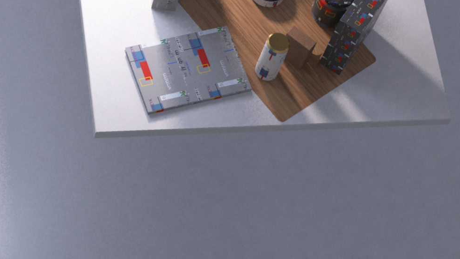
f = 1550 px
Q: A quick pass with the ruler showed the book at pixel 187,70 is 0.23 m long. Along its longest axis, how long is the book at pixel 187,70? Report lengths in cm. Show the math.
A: Real span ≈ 23.0 cm (your figure)
So the length is 23.0 cm.
